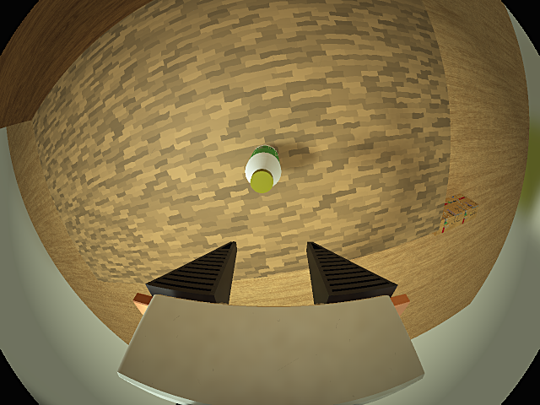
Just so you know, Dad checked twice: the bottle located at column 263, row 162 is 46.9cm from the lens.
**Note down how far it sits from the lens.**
46.9cm

